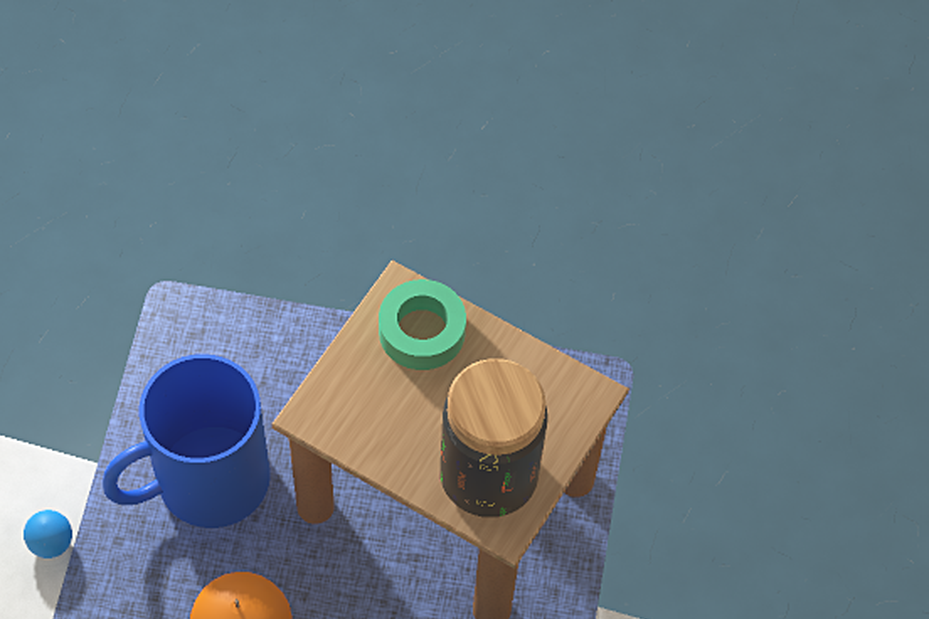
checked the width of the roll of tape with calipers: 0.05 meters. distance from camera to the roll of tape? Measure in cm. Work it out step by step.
True size = 5.0 cm (from the question)
Edge pixels: (379, 324), (465, 324)
Size in pixels = 465 − 379 = 86 px
Focal length ≈ 1900 px
Distance = focal length × true size / size in pixels = 1900 × 5.0 / 86 = 110.5 cm
